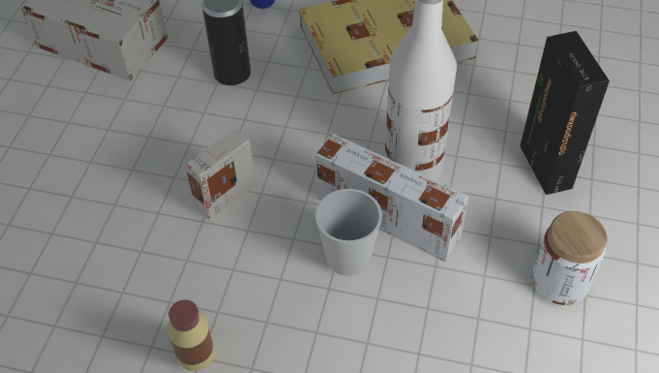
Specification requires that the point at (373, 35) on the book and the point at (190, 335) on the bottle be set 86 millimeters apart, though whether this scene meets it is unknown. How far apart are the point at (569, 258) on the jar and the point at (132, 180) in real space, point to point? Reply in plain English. It comes to 554 millimeters.
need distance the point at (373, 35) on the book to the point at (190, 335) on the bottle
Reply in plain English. roughly 538 millimeters
